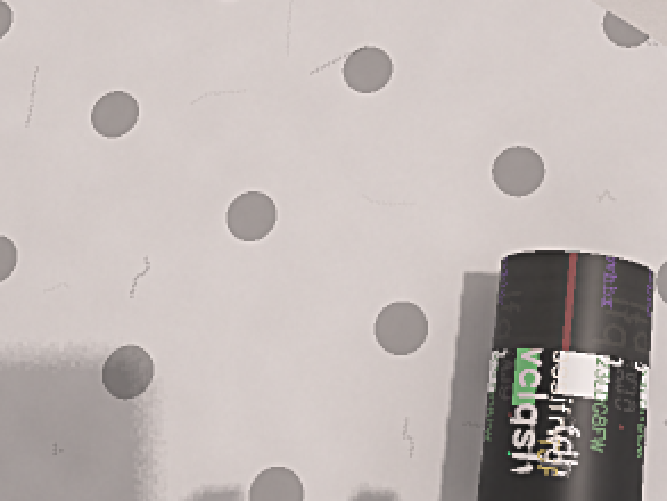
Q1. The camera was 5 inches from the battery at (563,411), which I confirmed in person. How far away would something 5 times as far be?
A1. 25 inches

